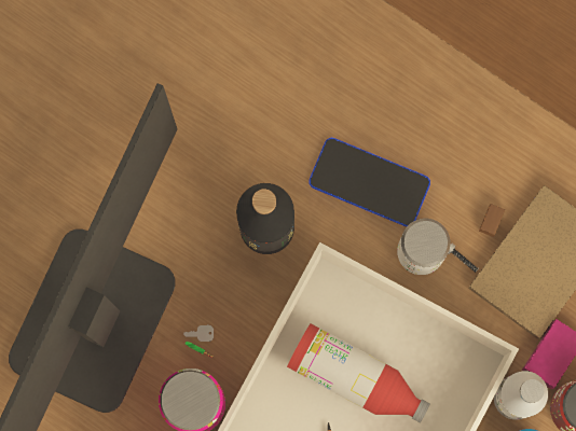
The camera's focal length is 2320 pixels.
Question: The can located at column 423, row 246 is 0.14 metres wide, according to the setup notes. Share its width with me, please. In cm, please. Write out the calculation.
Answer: Physical size ≈ 14.0 cm (from the question)
Answer: 14.0 cm
